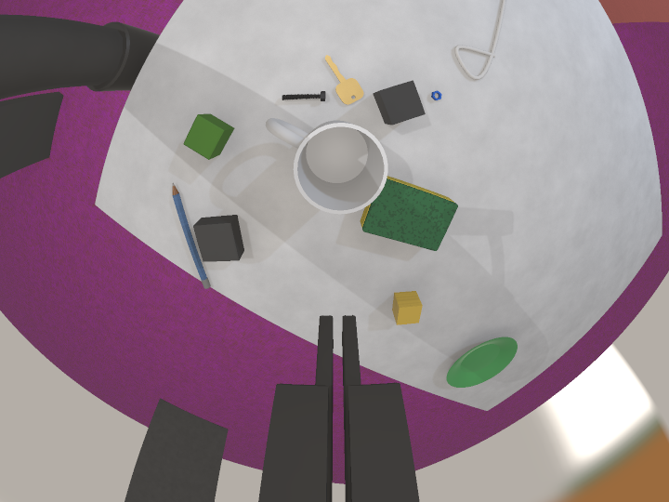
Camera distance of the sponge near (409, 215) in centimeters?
27.3 cm.
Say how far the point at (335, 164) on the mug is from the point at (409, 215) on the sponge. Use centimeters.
9.4 cm.
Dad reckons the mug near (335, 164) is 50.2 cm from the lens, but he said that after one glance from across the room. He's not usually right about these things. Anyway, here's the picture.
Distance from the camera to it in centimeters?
26.7 cm.
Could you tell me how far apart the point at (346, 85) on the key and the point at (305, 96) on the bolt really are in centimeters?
4.2 cm.
